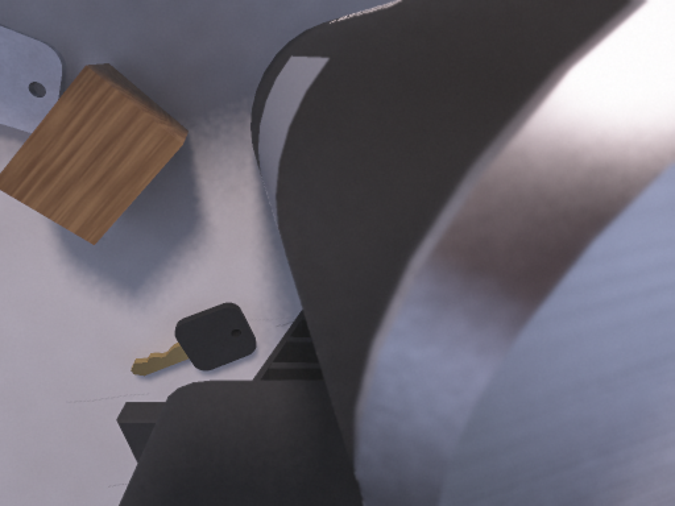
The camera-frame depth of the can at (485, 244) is 0.7 inches.
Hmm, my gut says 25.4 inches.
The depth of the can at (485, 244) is 0.7 inches.
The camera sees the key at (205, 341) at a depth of 6.1 inches.
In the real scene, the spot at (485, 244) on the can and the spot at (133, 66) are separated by 4.9 inches, point to point.
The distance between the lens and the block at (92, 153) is 3.9 inches.
